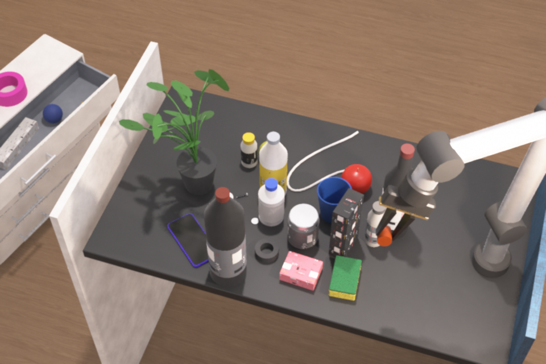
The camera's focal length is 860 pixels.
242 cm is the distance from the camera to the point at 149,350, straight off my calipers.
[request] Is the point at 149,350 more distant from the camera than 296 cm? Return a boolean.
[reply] False
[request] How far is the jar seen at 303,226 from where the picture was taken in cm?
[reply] 166 cm.
